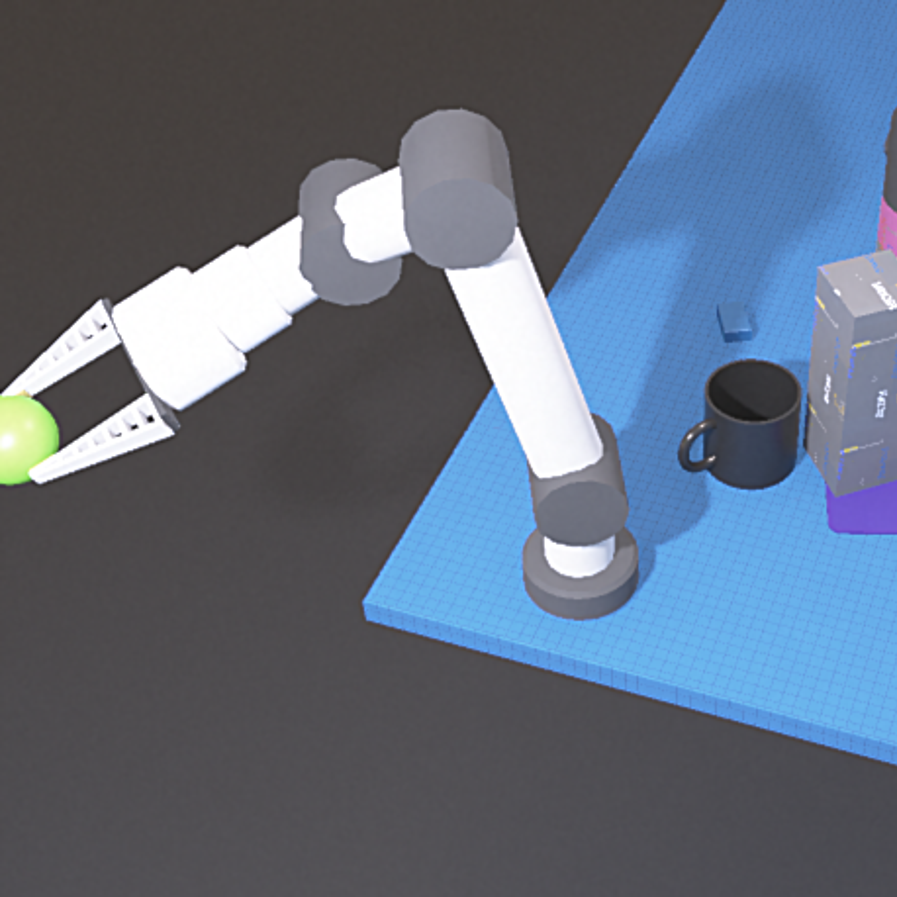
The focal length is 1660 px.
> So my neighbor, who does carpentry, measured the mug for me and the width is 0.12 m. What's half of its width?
0.06 m
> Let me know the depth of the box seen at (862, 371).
around 1.83 m
